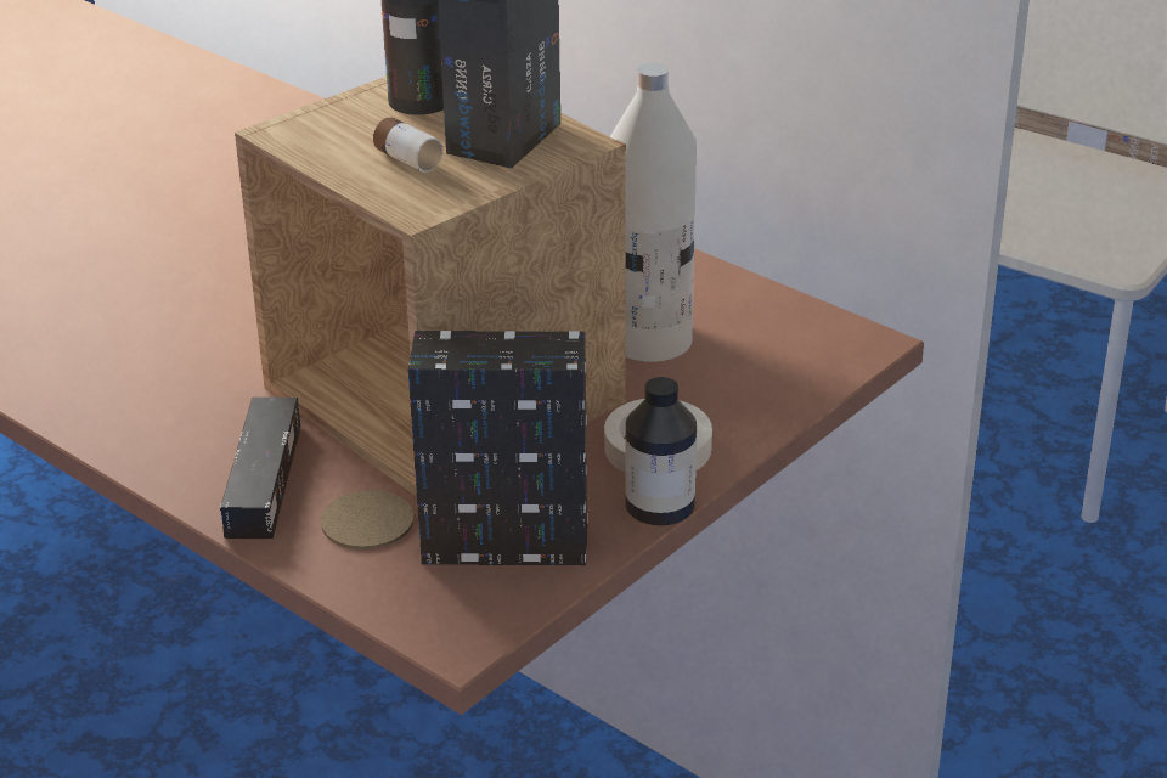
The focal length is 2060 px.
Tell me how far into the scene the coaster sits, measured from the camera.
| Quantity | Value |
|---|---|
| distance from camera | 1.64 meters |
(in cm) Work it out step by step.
Depth = 164.0 cm, as given
So the depth is 164.0 cm.
